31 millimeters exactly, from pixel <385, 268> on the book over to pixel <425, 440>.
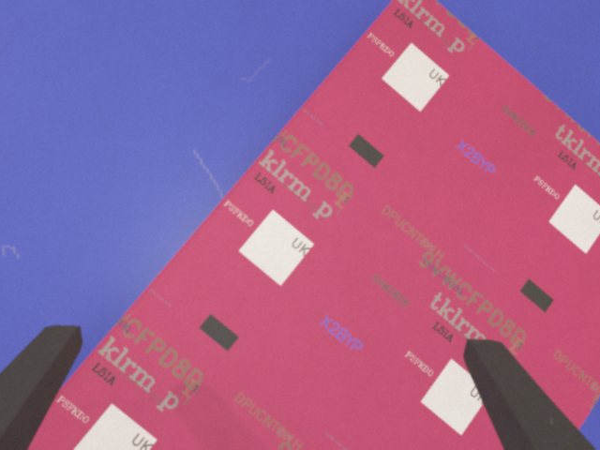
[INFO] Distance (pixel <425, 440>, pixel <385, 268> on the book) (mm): 31
